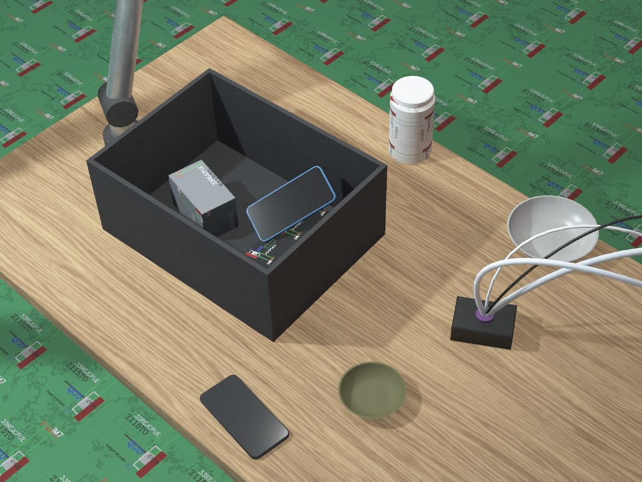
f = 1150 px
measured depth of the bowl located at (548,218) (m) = 2.02
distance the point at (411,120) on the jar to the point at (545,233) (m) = 0.41
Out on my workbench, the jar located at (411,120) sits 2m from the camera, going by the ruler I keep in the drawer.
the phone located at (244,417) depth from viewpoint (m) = 1.73
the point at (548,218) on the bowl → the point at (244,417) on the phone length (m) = 0.64
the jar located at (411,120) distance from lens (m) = 2
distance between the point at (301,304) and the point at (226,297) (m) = 0.12
